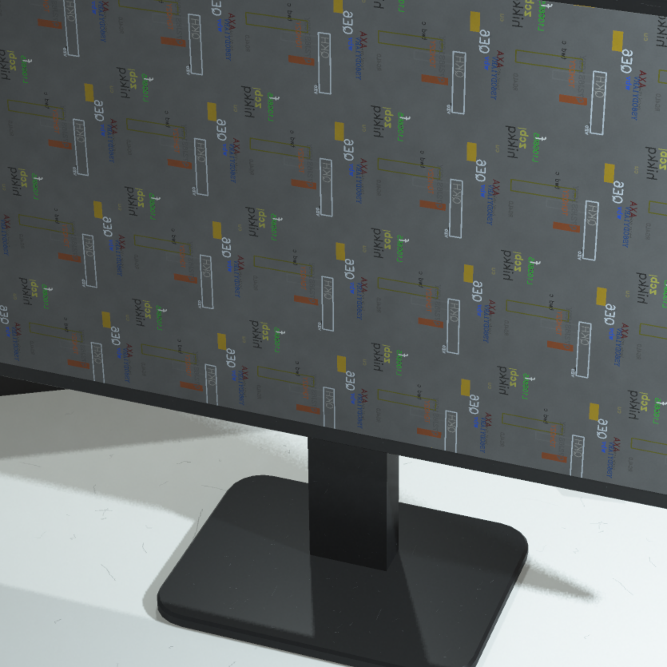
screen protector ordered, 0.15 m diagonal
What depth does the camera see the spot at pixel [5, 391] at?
approximately 1.7 m
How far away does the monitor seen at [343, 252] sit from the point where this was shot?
approximately 1.4 m
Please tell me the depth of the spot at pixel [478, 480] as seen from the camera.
approximately 1.6 m
